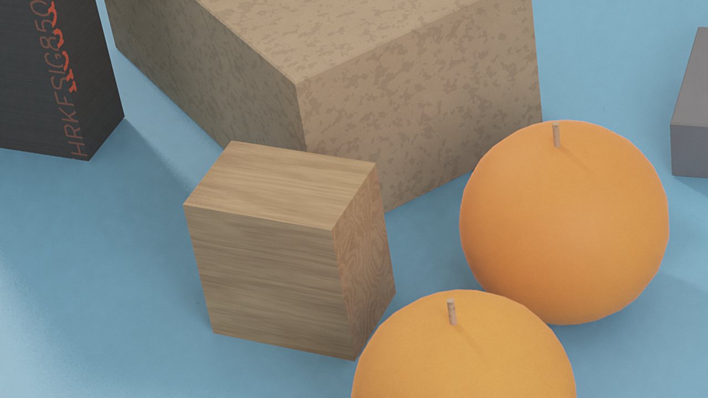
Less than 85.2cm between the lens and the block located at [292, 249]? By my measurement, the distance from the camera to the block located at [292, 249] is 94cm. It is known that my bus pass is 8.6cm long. No.
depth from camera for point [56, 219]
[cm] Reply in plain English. Measured from the camera, point [56, 219] is 109.9cm away.
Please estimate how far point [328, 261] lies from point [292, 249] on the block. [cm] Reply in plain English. Taking depth into account, point [292, 249] on the block and point [328, 261] are 1.9cm apart.
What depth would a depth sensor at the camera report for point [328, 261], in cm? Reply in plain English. Point [328, 261] is at a depth of 93.5cm.
